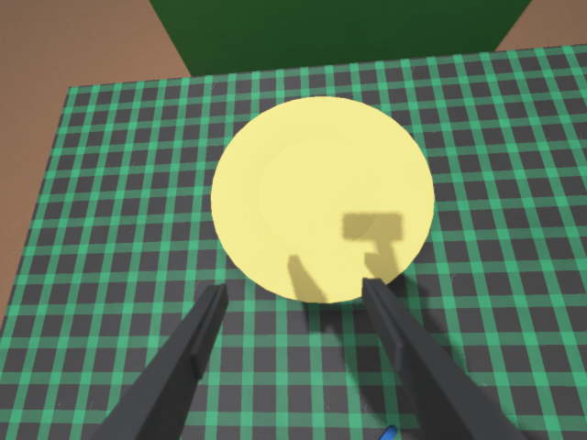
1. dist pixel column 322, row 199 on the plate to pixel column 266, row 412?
199 millimetres.
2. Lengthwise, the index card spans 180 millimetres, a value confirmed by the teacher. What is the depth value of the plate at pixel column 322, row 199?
266 millimetres.
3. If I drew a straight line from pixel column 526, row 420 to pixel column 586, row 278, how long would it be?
134 millimetres.
